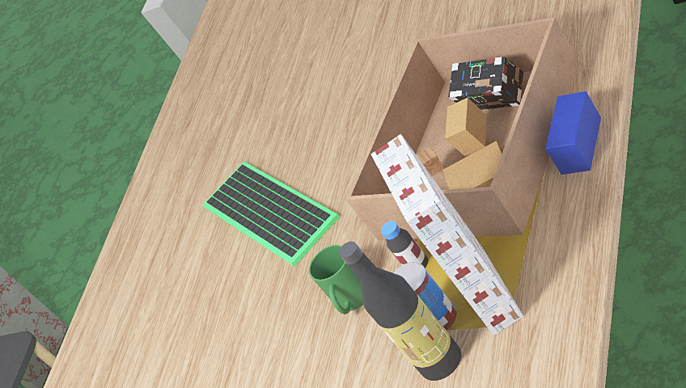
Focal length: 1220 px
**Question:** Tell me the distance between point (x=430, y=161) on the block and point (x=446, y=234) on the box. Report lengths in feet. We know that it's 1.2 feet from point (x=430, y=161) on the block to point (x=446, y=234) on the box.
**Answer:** 1.2 feet

